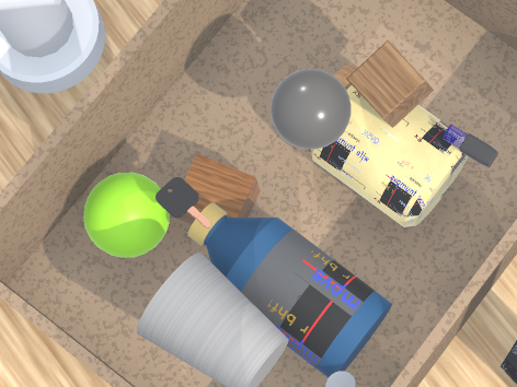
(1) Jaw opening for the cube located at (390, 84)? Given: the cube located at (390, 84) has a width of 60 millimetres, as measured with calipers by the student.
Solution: That's given as 60 millimetres.
